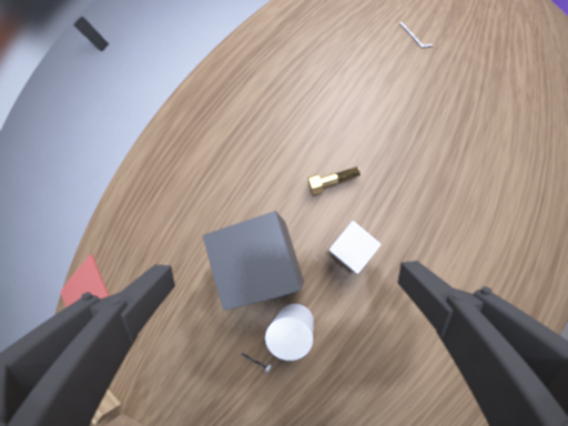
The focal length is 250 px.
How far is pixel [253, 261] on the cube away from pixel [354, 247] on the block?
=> 6.4 cm
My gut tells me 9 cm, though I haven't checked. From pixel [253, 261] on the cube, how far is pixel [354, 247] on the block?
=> 6.4 cm
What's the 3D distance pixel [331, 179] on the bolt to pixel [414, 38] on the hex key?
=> 20.1 cm
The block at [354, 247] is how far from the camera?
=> 15 cm
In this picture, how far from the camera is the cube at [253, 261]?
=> 13.4 cm
